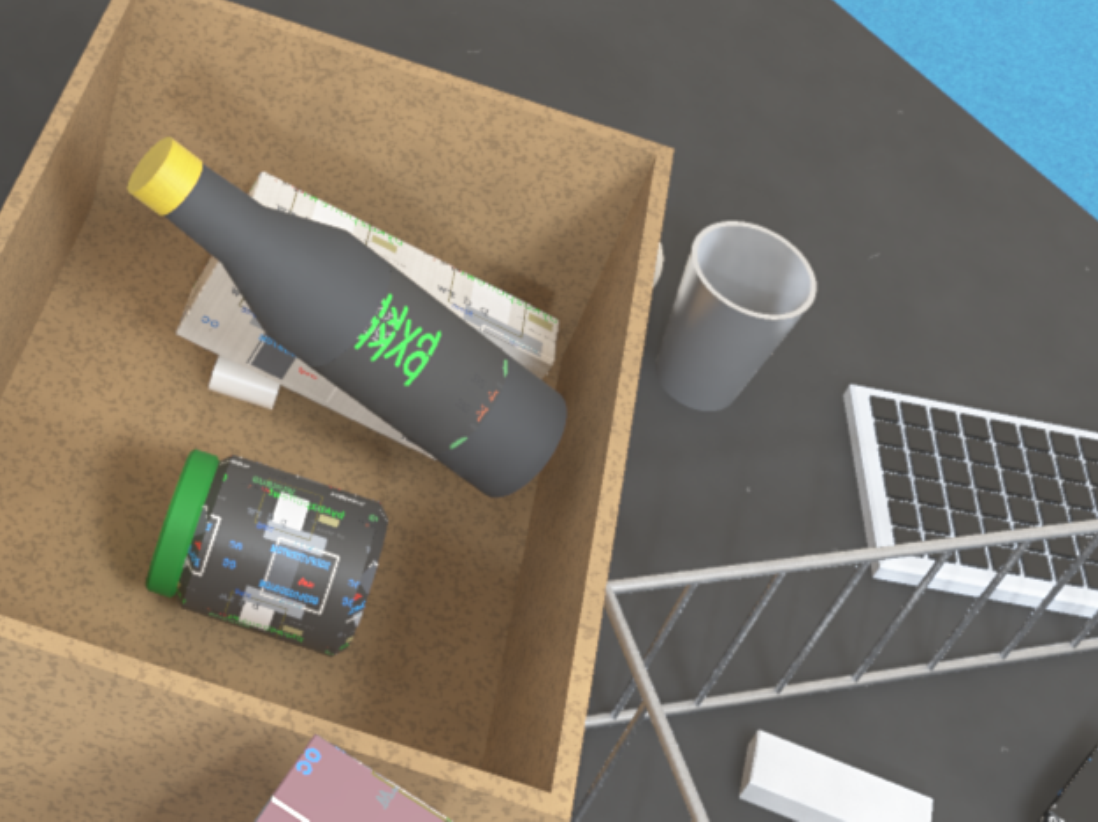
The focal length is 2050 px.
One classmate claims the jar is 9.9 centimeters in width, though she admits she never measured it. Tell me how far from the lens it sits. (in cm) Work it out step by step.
True span ≈ 10.0 cm
Edge pixels: (165, 517), (370, 584)
Span in pixels = √((370 - 165)² + (584 - 517)²) = 216 px
Distance from the camera = focal length · true span / span in pixels = 2050 · 10.0 / 216 = 94.9 cm
